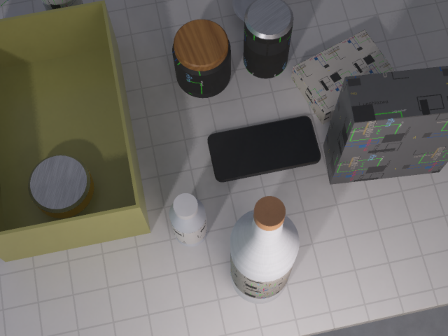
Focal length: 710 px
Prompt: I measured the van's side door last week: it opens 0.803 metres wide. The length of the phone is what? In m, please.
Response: 0.152

